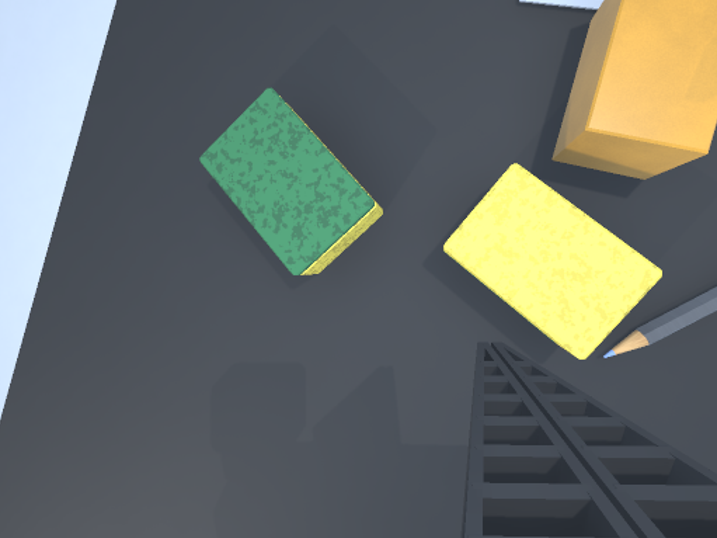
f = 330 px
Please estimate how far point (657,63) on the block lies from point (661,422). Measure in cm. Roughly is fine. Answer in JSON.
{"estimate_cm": 18}
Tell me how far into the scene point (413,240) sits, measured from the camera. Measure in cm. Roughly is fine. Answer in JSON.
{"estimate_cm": 20}
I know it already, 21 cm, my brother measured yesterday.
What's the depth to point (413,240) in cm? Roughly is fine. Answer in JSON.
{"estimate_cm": 21}
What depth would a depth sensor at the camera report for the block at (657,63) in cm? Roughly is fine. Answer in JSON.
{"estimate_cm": 13}
